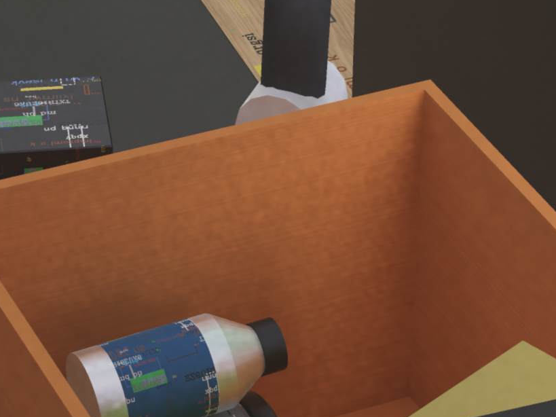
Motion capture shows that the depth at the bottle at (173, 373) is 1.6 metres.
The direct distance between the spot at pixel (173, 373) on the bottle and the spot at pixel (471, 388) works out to 0.17 metres.
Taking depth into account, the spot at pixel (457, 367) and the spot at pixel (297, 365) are 0.09 metres apart.
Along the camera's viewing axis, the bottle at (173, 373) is 1.6 metres out.
